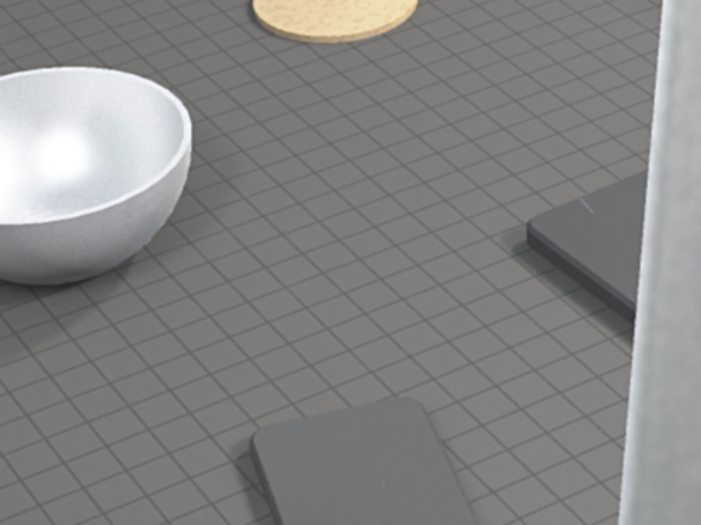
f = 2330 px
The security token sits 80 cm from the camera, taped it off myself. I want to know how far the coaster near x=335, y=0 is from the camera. It's roughly 123.9 cm from the lens.
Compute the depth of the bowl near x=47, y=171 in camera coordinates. Roughly 109.8 cm from the viewpoint.
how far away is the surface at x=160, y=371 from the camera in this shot Depth: 98.5 cm.
